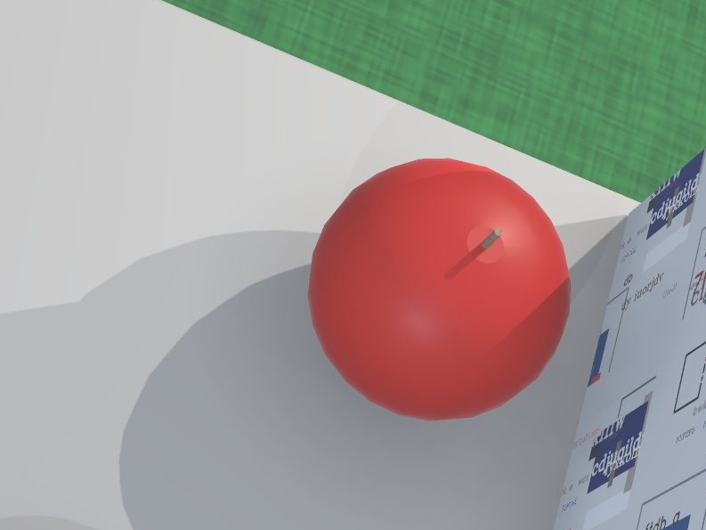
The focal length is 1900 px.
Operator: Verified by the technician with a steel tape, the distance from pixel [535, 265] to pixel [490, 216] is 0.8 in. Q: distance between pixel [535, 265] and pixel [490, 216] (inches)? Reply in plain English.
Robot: Using the given value, 0.8 in.
